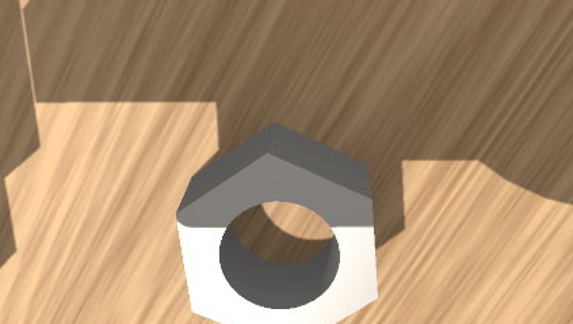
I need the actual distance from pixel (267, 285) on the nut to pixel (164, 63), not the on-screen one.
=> approximately 35 millimeters
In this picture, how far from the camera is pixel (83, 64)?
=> approximately 109 millimeters
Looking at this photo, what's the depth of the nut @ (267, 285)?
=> approximately 111 millimeters
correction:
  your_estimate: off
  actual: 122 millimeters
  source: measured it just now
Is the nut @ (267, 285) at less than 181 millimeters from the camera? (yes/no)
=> yes
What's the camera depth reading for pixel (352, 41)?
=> approximately 116 millimeters
